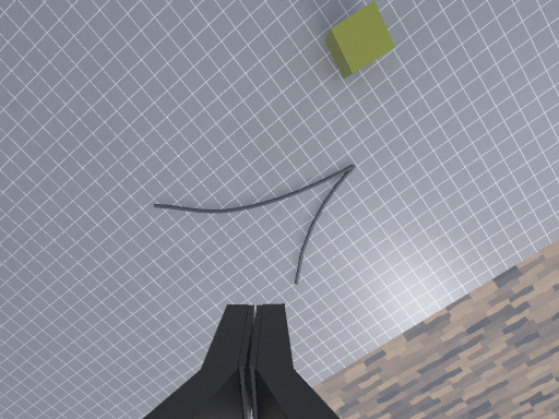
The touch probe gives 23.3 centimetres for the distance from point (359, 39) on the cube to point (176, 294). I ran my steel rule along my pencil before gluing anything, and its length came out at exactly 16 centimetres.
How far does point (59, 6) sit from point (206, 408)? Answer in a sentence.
The vector from point (206, 408) to point (59, 6) has a length of 25.7 centimetres.

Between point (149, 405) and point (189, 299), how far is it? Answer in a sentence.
A string stretched from point (189, 299) to point (149, 405) would measure 12.8 centimetres.

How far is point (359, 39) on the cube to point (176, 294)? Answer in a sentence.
The segment joining point (359, 39) on the cube and point (176, 294) has a length of 23.3 centimetres.

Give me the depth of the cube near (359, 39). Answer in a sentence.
Measured from the camera, the cube near (359, 39) is 17.9 centimetres away.

